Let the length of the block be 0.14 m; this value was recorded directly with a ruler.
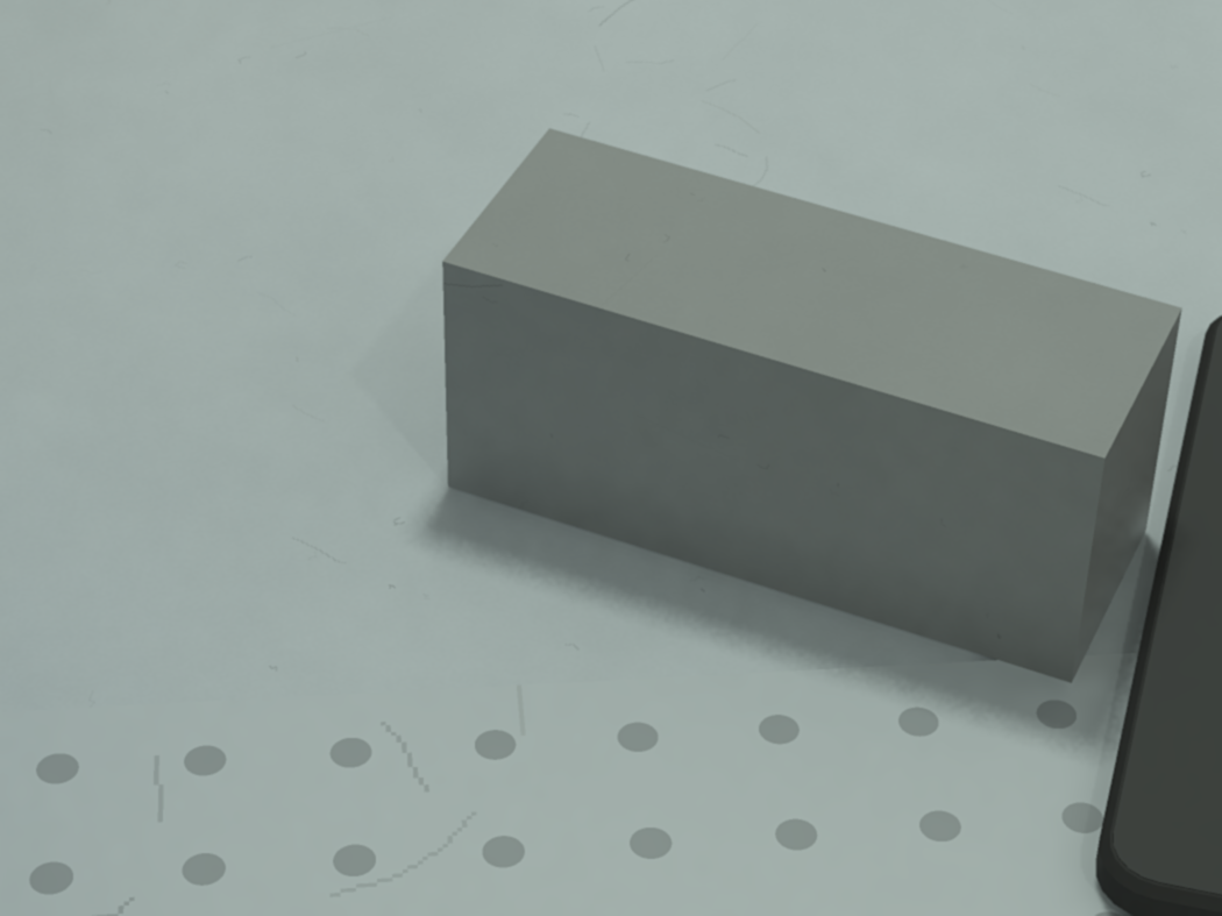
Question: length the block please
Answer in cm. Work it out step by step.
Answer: Real size = 14.0 cm (as stated)
There's nothing to calculate: the length is 14.0 cm.
